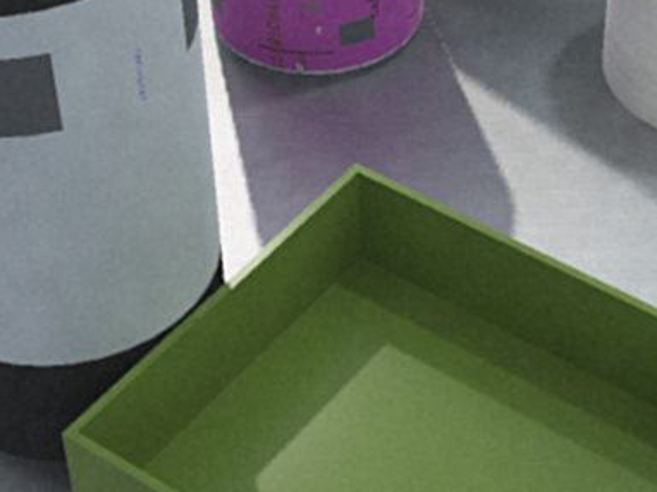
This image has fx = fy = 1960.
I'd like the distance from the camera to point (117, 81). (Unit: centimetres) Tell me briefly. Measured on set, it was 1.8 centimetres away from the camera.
I think there's been a mix-up: it looks like 46.5 centimetres, not 1.8 centimetres.
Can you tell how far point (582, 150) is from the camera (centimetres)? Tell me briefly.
63.4 centimetres from the camera.
